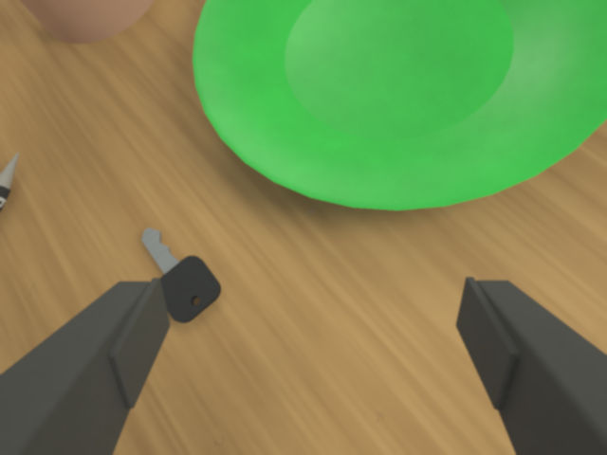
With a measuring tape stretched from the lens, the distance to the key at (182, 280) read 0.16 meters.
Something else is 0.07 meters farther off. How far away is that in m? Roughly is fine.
It works out to 0.23 meters.

